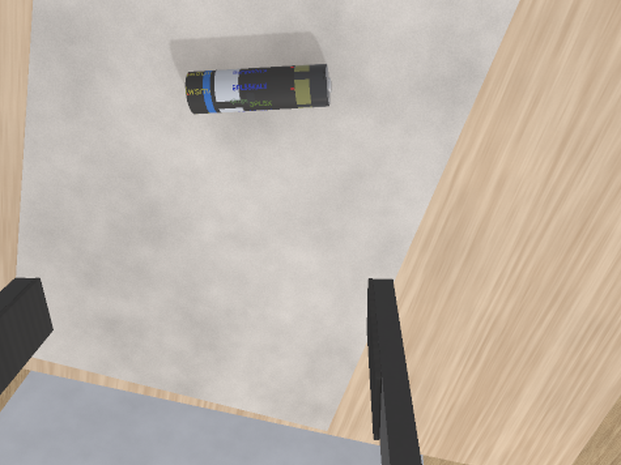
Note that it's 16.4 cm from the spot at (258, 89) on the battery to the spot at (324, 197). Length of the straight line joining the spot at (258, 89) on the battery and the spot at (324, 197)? 16.4 cm.
